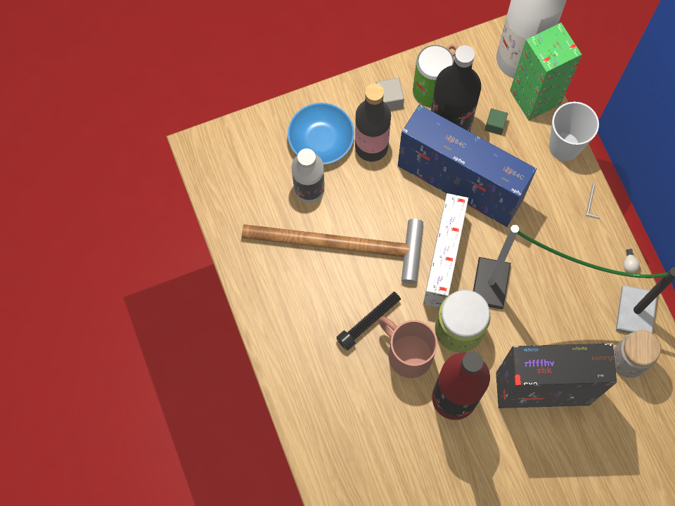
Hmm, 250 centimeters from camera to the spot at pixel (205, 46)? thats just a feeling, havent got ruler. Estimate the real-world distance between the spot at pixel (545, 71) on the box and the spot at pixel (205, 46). 143 centimeters
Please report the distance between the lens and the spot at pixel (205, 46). 315 centimeters
